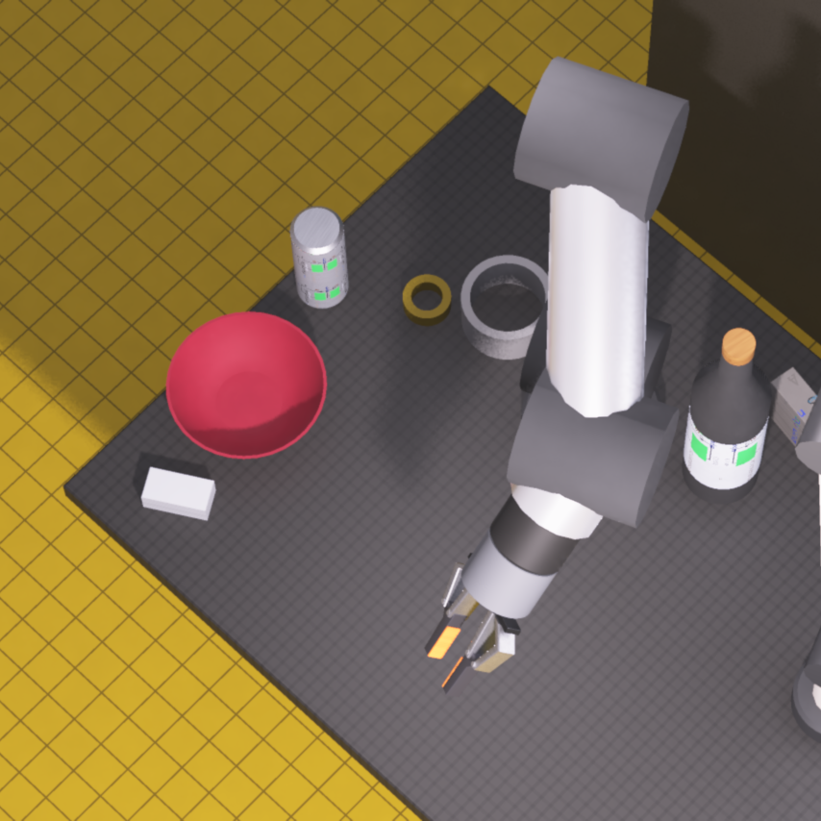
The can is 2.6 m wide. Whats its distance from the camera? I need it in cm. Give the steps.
2.6 m can't be right, so I'll go by the picture.
Actual size ≈ 5.1 cm
Opposite edges: (293, 259), (345, 255)
Size in pixels = √((345 - 293)² + (259 - 255)²) = 52 px
Focal length ≈ 3600 px
Distance = focal length · actual size / size in pixels = 3600 · 5.1 / 52 = 353.1 cm
